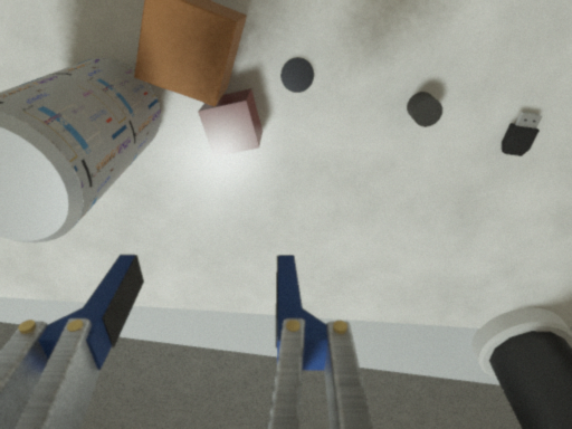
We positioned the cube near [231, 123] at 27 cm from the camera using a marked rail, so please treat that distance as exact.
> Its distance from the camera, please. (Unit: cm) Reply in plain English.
27 cm from the camera.
